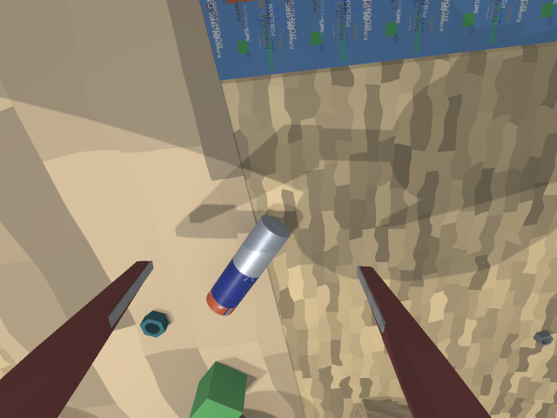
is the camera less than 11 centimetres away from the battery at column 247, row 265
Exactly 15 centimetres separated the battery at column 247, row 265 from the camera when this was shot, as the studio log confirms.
no
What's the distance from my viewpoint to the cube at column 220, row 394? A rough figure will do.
19 centimetres
